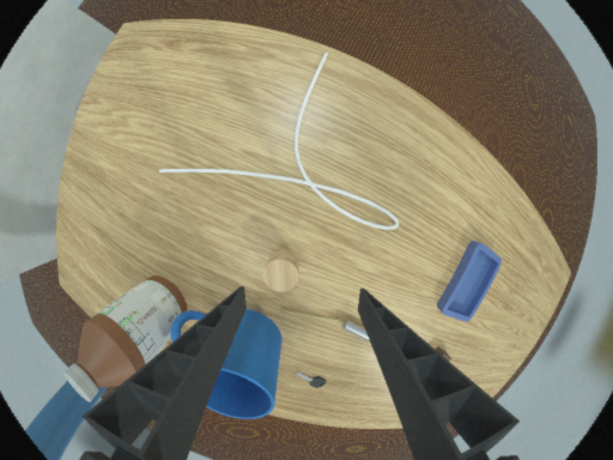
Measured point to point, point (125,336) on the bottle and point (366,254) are 23.7 cm apart.
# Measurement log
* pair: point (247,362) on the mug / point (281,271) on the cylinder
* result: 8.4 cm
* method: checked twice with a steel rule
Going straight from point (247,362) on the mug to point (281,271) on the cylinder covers 8.4 cm.
